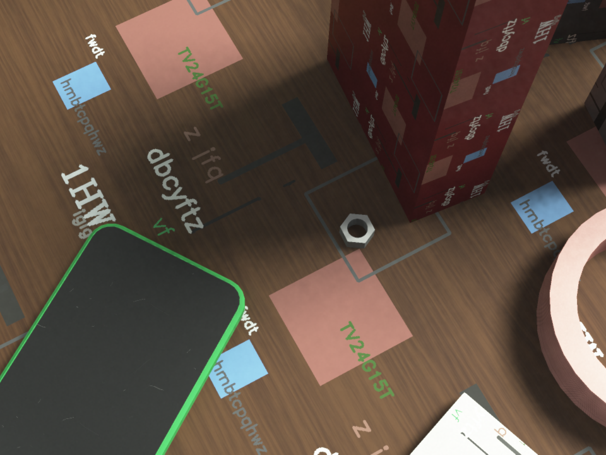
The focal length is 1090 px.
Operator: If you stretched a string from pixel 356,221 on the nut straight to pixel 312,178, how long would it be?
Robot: 2.9 cm or so.
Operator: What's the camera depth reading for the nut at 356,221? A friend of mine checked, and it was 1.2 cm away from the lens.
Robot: I think there's been a mix-up: it looks like 46.8 cm, not 1.2 cm.
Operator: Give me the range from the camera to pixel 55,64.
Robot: Somewhere near 49.8 cm.
